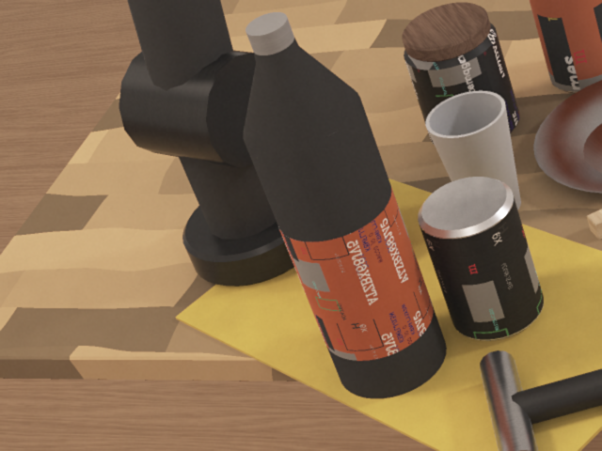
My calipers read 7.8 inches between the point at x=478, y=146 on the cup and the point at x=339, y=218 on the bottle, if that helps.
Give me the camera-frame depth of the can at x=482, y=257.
42.2 inches
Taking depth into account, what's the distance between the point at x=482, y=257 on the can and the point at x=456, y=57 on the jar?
9.8 inches
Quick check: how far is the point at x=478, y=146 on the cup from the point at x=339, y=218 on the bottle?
7.8 inches
